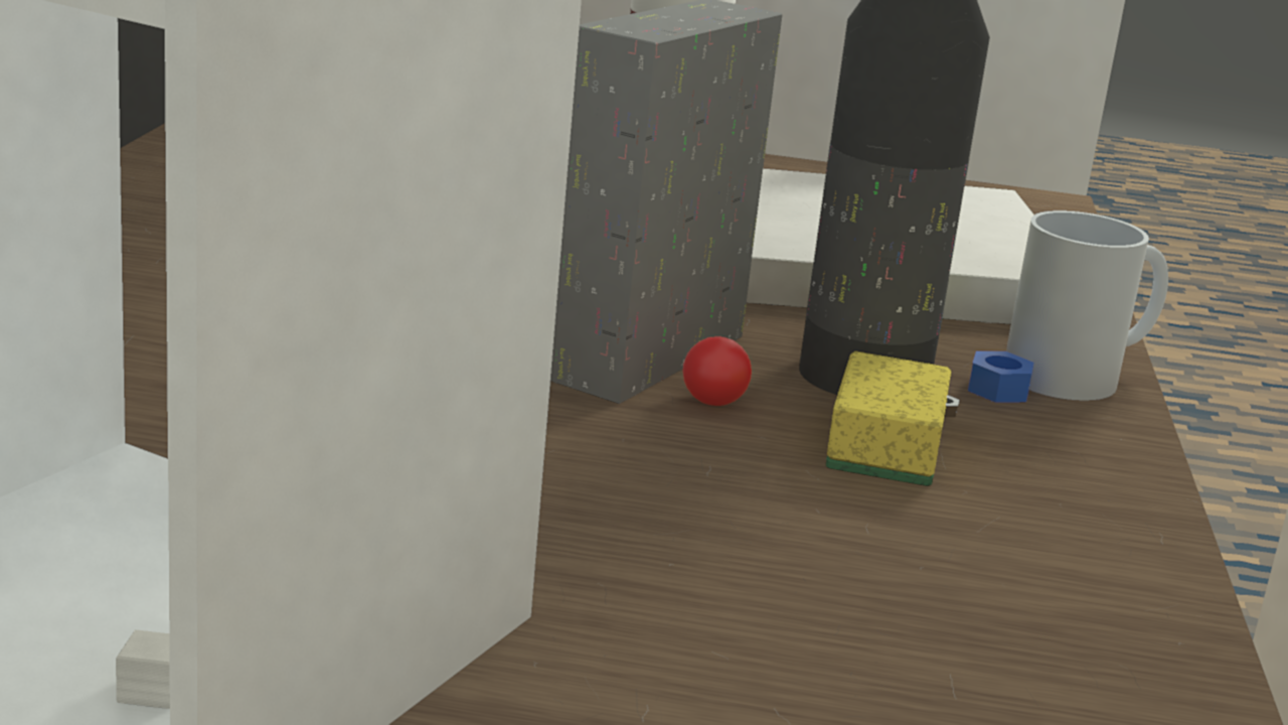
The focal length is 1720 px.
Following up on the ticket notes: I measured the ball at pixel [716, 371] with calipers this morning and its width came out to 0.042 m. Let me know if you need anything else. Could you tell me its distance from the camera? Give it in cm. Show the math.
Actual span: about 4.2 cm, as given
Edges: (682, 371), (751, 371)
Apparent span = 751 - 682 = 69 px
Depth = focal length * actual span / apparent span = 1720 * 4.2 / 69 = 104.7 cm
